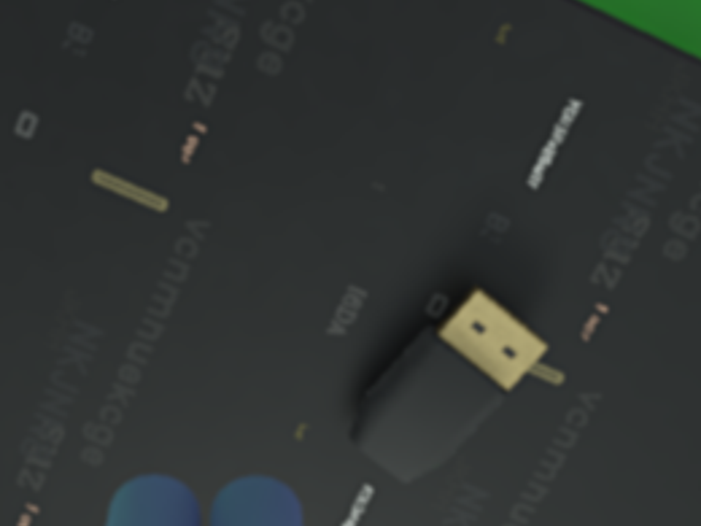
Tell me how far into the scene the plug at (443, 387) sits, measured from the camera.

19.7 cm.

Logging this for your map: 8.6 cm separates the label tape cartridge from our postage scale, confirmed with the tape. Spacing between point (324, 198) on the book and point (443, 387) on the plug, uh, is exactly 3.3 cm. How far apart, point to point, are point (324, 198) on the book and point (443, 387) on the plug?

3.3 cm.

